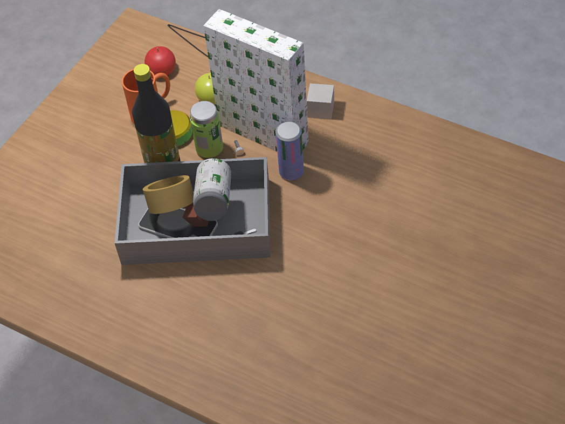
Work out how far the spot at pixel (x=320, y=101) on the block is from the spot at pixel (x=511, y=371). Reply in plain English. approx 2.4 feet
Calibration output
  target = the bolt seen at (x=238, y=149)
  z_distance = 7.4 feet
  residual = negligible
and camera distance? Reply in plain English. That's 7.4 feet.
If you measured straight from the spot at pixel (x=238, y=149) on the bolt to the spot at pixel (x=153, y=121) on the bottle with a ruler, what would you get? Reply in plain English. I get 0.8 feet.
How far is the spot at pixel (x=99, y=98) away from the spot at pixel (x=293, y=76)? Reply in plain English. Straight line: 1.8 feet.
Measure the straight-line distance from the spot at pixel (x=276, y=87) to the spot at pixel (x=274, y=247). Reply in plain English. I get 1.1 feet.
